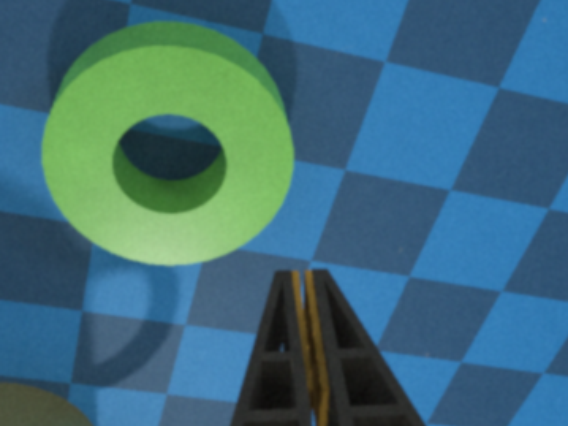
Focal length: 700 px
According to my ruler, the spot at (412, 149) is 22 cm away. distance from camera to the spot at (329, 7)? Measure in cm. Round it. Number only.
19
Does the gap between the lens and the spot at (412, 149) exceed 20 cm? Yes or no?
yes
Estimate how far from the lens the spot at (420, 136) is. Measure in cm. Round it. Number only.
22
